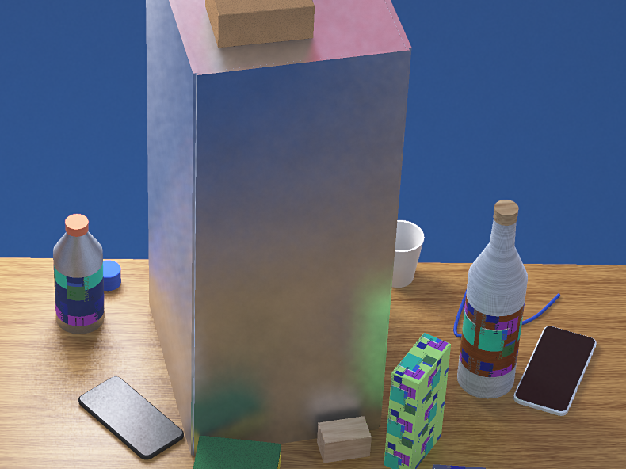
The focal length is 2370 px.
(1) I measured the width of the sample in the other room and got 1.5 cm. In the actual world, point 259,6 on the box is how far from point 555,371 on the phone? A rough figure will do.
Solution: 78 cm
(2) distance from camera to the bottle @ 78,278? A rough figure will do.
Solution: 312 cm
